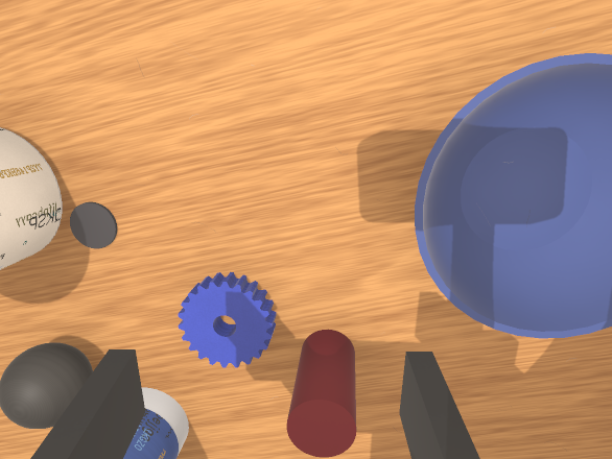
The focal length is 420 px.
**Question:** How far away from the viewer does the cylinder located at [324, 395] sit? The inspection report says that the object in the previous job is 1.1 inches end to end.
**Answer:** 6.5 inches

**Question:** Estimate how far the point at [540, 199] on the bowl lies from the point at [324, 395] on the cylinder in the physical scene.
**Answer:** 4.8 inches

